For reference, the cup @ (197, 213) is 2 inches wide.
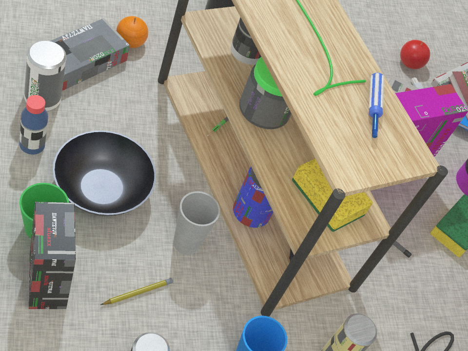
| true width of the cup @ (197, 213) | 2 inches. |
